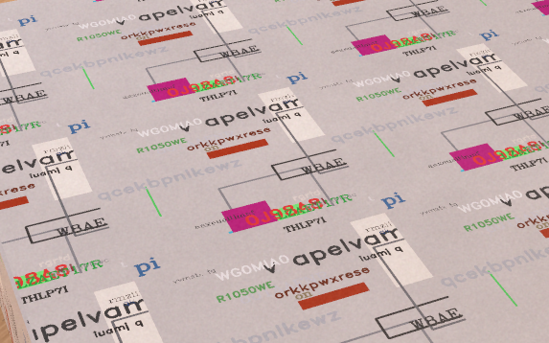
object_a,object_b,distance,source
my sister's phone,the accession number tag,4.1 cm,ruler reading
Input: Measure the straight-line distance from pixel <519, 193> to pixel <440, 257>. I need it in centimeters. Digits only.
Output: 3
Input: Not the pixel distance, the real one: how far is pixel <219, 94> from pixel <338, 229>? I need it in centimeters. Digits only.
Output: 6.2
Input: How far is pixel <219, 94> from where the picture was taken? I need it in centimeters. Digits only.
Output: 31.5
